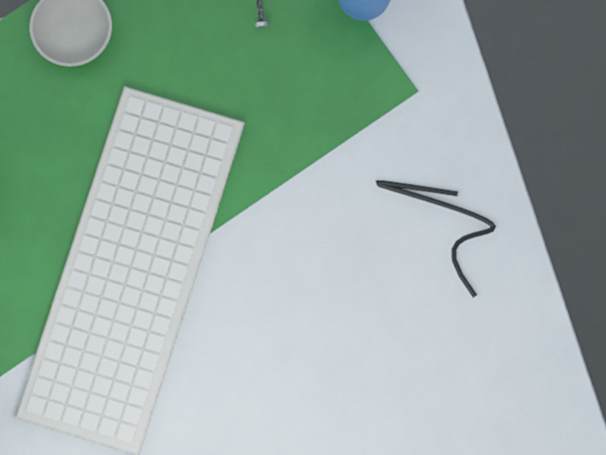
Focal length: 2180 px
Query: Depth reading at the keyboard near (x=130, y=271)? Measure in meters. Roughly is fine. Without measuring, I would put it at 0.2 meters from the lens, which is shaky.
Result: 2.2 meters
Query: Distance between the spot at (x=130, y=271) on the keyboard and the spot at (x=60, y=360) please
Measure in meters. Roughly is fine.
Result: 0.1 meters
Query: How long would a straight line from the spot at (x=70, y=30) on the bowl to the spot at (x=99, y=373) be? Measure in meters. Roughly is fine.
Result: 0.4 meters
